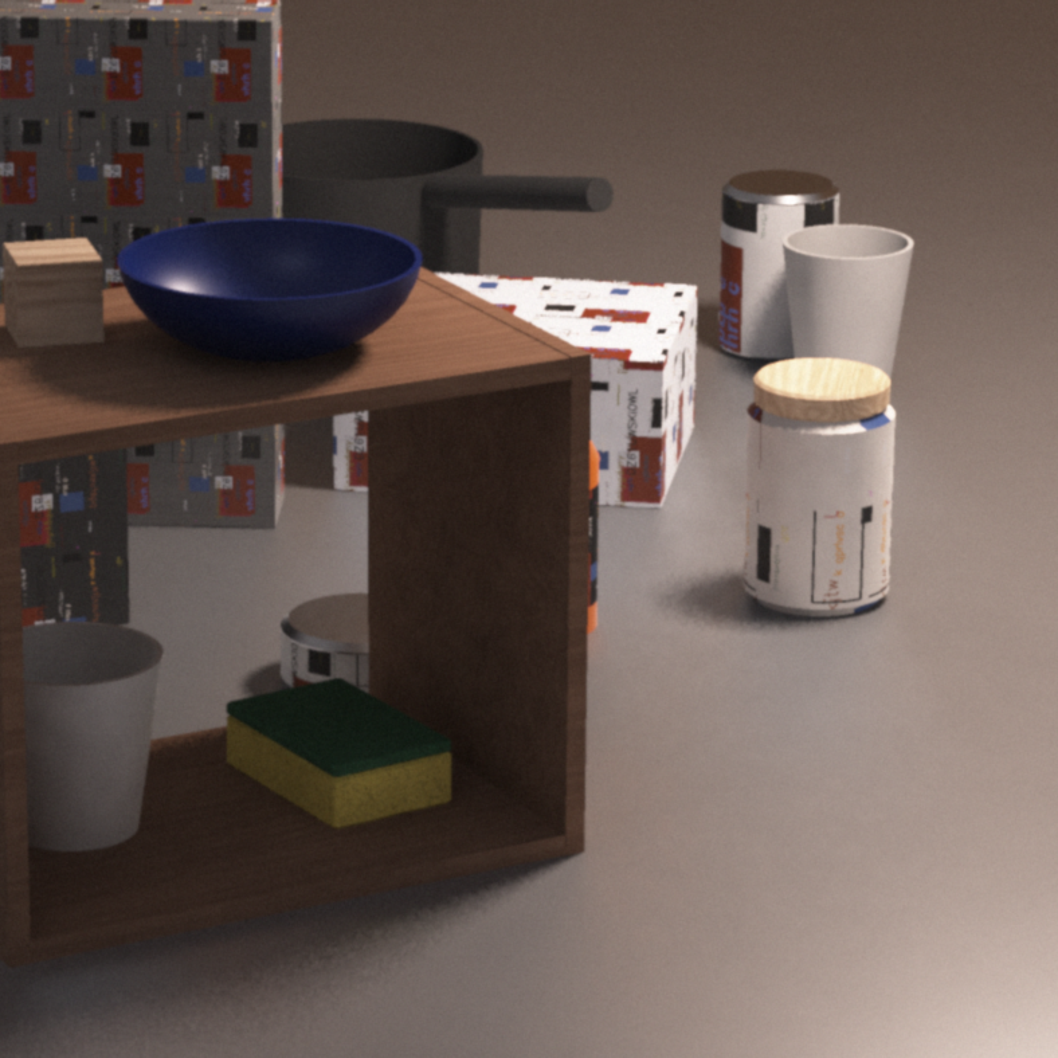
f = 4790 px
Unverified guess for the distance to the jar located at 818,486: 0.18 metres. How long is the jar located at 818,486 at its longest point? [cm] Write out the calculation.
Depth: about 259.1 cm
Opposite edges: (815, 615), (822, 359)
Apparent size = sqrt((822 - 815)^2 + (615 - 359)^2) = 256 px
Real size = depth * apparent size / focal length = 259.1 * 256 / 4790 = 13.8 cm
